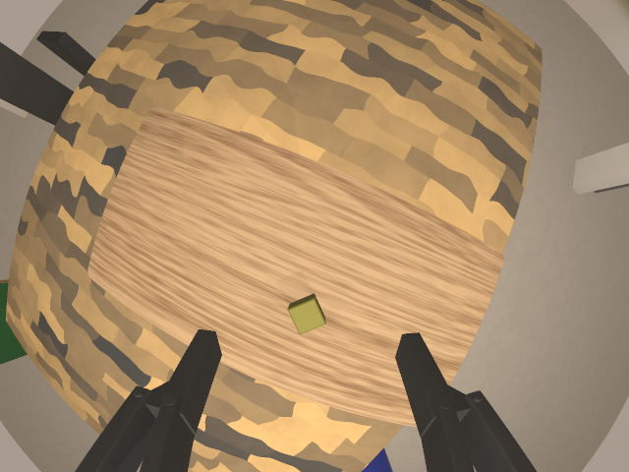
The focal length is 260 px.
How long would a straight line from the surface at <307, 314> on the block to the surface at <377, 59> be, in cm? A straight line from the surface at <307, 314> on the block to the surface at <377, 59> would be 30.7 cm long.
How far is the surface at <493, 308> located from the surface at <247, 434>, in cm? The Euclidean distance from the surface at <493, 308> to the surface at <247, 434> measures 132.7 cm.
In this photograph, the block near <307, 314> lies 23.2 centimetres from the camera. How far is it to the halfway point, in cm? That would be 11.6 cm.
